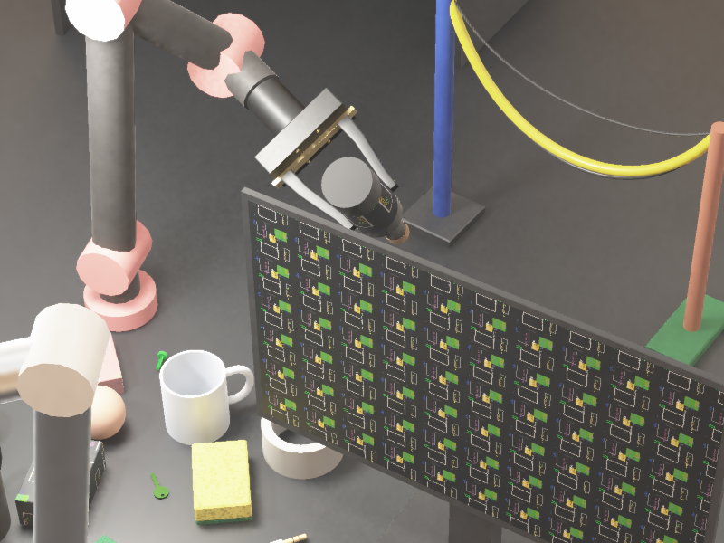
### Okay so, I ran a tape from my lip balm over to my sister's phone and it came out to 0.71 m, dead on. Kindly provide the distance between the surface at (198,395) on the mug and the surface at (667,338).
0.61 m

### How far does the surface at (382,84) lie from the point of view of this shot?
2.89 m

